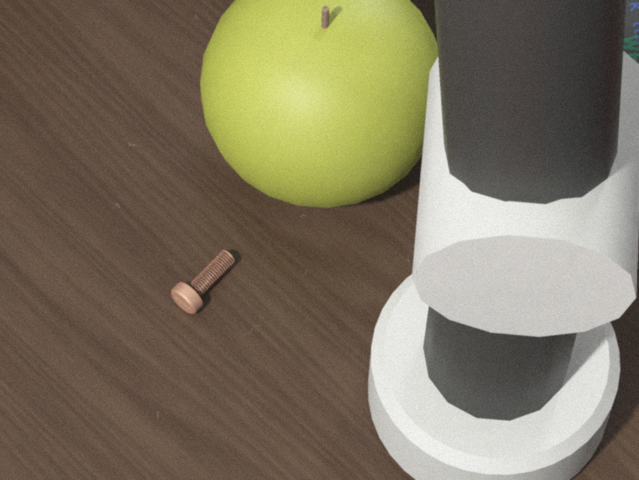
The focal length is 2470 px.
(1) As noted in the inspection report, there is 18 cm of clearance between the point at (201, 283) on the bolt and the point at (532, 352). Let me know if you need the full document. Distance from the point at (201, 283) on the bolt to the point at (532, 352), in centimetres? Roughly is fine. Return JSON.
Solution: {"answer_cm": 18}
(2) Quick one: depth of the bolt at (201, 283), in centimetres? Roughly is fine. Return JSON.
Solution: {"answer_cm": 107}
